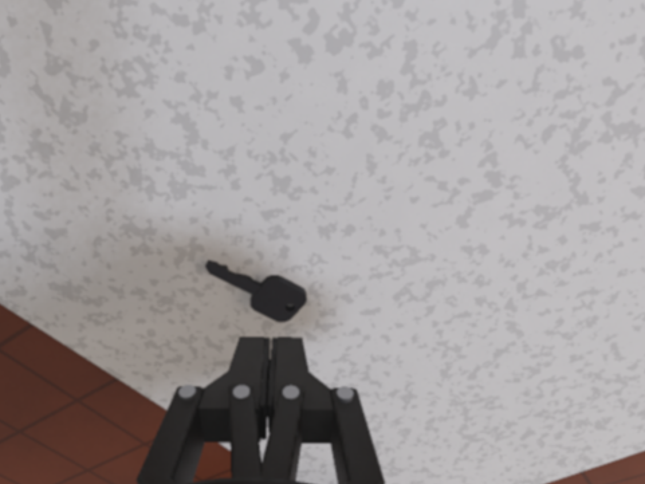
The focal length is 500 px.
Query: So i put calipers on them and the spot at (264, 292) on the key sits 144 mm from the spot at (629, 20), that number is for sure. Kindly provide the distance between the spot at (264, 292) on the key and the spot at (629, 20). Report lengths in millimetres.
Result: 144 mm
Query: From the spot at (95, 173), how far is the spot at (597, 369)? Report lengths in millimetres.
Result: 227 mm
